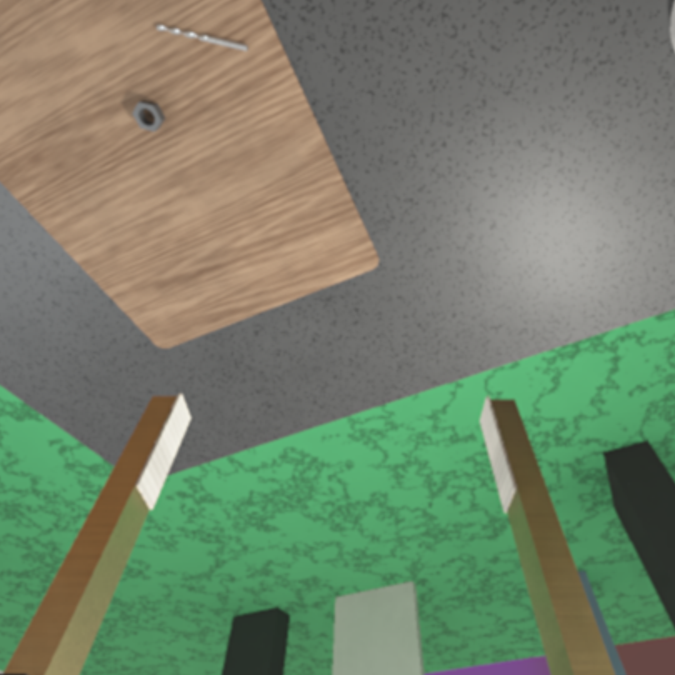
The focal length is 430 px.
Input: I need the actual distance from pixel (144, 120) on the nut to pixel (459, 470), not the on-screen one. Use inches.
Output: about 72.8 inches
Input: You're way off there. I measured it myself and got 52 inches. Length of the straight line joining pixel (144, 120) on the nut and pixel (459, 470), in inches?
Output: 52 inches
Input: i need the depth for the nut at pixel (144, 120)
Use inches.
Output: about 10.1 inches
